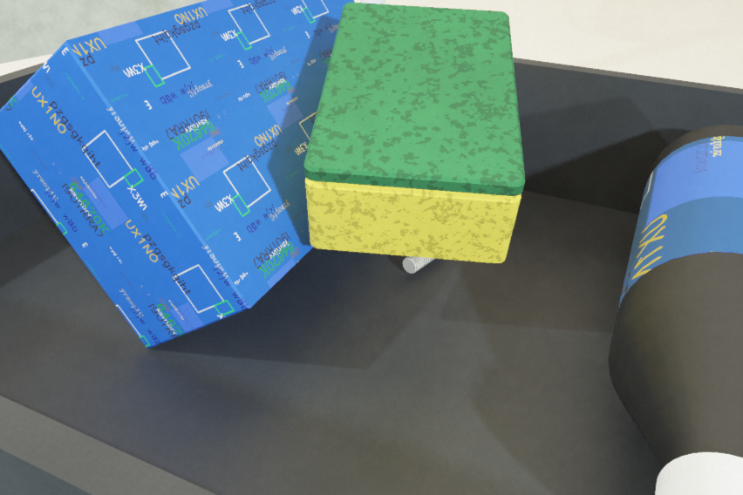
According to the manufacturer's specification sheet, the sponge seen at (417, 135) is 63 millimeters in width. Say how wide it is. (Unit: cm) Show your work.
True size ~ 6.3 cm (given)
There's nothing to calculate: the width is 6.3 cm.
